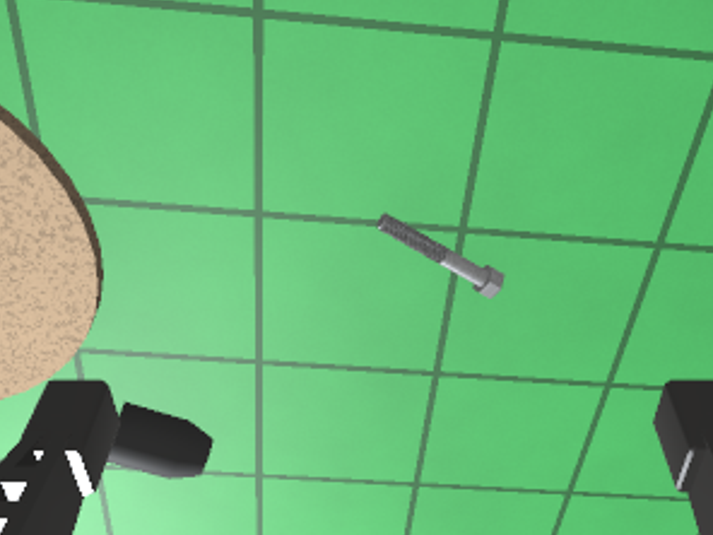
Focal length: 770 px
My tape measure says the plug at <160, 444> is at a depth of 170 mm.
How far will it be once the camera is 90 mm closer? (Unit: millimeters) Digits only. 80
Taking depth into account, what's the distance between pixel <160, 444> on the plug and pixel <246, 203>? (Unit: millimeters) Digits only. 60
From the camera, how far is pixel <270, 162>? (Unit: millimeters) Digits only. 138
